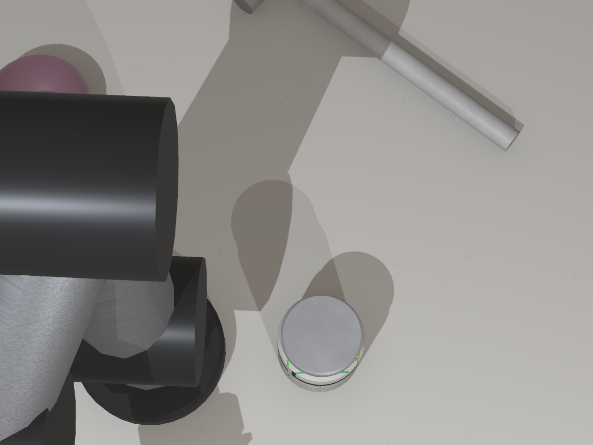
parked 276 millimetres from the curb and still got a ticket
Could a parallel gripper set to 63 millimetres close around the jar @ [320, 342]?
No
